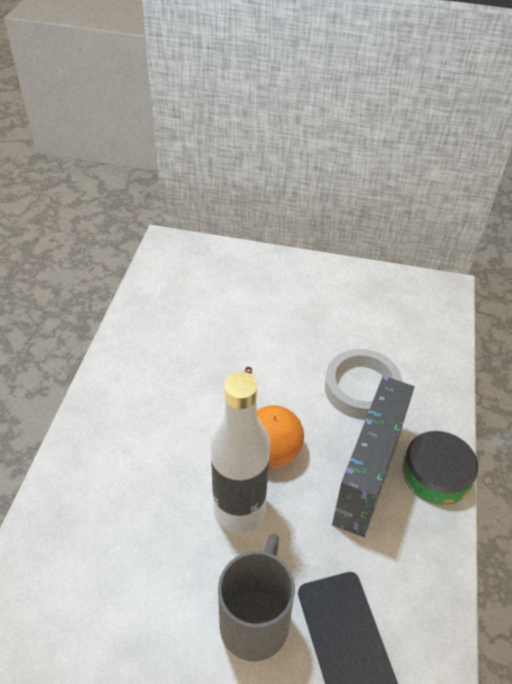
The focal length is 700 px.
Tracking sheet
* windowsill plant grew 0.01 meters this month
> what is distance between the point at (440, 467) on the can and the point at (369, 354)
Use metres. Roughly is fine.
0.19
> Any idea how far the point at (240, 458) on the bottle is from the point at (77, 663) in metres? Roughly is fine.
0.26
